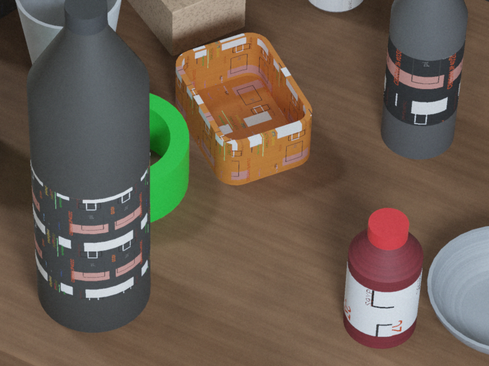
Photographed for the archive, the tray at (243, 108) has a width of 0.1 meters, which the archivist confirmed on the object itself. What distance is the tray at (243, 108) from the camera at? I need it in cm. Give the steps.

Real size = 10.0 cm (as stated)
Edge pixels: (193, 138), (292, 78)
Apparent size = √((292 - 193)² + (138 - 78)²) = 116 px
Focal length ≈ 2760 px
Depth = focal length · real size / apparent size = 2760 · 10.0 / 116 = 237.9 cm
